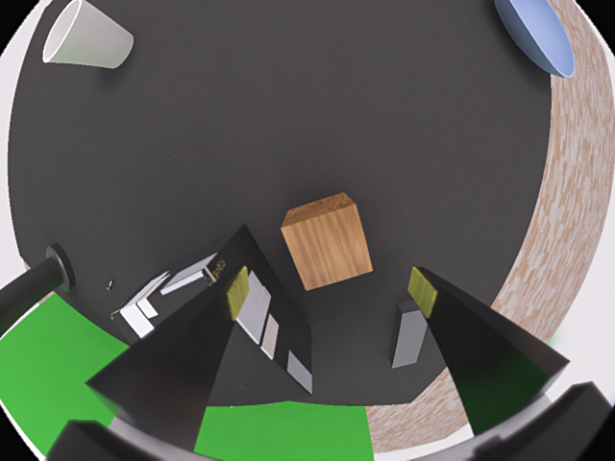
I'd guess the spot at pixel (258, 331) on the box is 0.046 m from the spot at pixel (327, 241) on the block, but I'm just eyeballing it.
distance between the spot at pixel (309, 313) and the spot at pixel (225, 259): 0.124 m
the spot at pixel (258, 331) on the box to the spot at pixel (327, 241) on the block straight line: 0.074 m
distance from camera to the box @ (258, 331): 0.13 m
